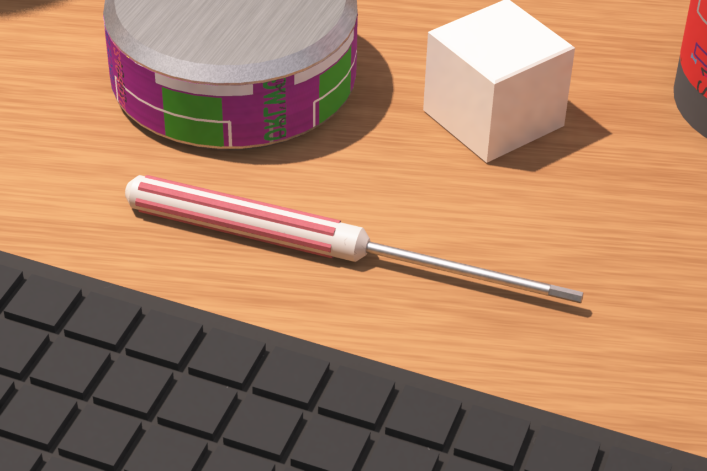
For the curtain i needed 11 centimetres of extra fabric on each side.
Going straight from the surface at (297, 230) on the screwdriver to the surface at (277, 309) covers 3 centimetres.
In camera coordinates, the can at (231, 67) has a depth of 50 centimetres.
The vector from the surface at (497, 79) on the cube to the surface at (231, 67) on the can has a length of 8 centimetres.
